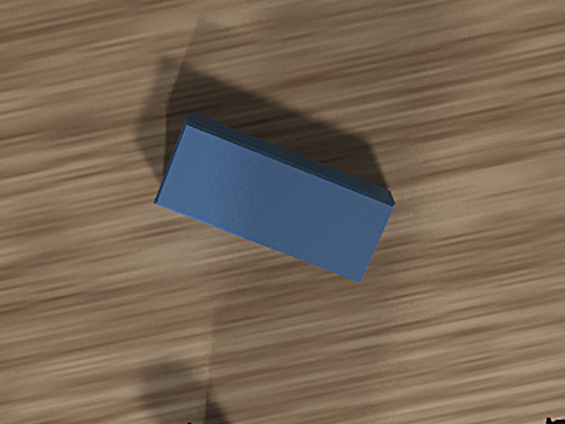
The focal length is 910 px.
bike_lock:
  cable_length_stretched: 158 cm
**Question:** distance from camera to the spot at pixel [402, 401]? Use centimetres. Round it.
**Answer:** ~50 cm.

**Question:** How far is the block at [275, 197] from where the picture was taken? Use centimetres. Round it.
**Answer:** ~44 cm.

